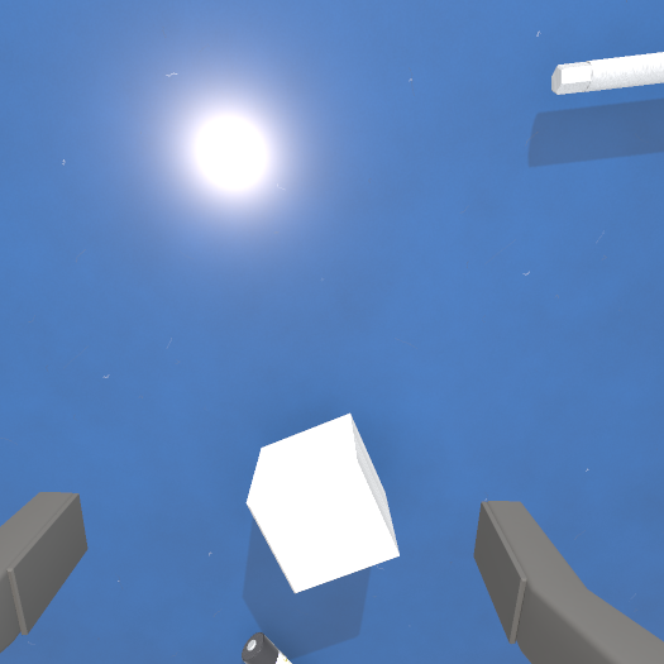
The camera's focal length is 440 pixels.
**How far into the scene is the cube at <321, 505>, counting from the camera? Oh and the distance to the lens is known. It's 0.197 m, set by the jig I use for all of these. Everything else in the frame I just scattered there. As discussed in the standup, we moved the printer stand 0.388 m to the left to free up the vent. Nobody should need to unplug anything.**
0.197 m

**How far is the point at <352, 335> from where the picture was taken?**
about 0.234 m

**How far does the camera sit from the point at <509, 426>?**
about 0.249 m

